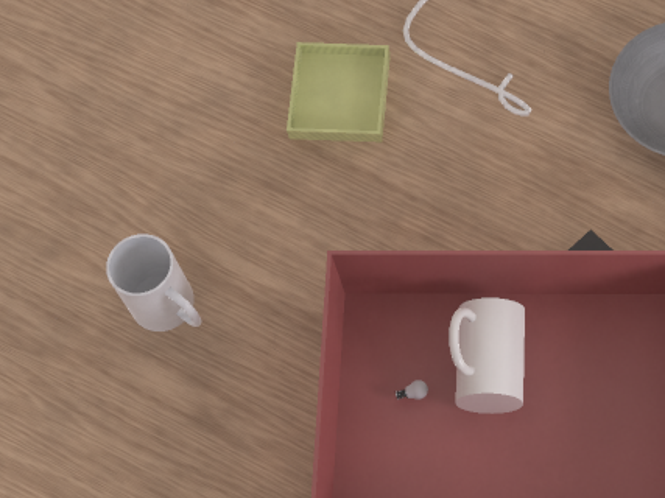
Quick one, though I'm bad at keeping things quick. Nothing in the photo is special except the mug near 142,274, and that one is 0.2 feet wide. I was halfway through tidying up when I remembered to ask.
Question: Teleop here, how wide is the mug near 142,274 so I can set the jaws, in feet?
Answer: 0.2 feet

